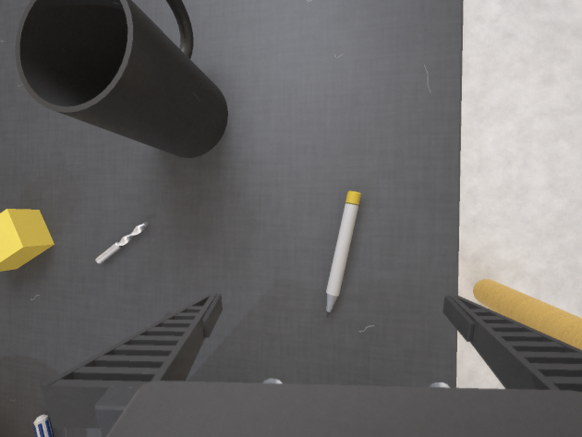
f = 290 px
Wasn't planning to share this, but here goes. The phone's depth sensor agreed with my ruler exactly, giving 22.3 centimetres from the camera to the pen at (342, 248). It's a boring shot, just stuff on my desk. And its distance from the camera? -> 22.3 centimetres
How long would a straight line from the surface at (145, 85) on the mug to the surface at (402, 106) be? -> 18 centimetres
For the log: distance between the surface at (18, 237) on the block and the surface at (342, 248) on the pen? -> 29.1 centimetres
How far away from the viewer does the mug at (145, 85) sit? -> 15.8 centimetres
